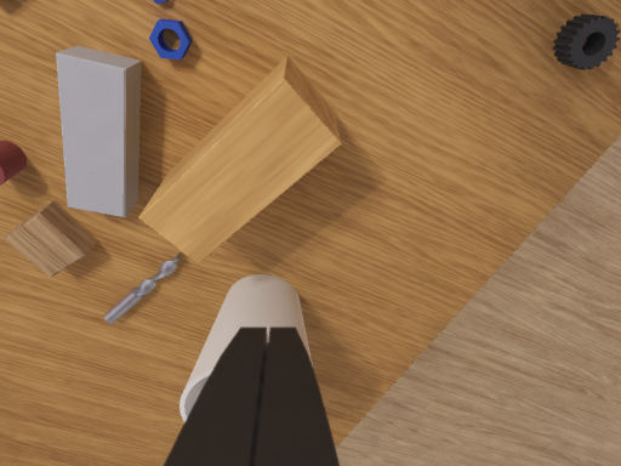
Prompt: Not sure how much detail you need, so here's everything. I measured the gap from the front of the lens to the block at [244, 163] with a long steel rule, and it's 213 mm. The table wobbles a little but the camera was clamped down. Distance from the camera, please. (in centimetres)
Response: 21.3

